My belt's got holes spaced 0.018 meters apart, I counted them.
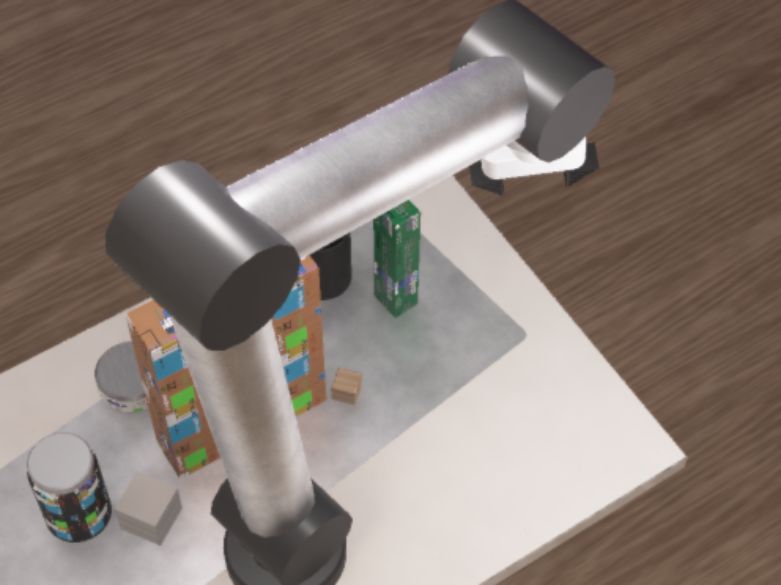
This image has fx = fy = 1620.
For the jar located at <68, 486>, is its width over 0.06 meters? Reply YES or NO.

YES

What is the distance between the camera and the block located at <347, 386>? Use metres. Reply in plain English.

Roughly 1.96 meters from the viewpoint.

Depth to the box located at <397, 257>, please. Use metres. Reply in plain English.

Estimated at 1.94 meters.

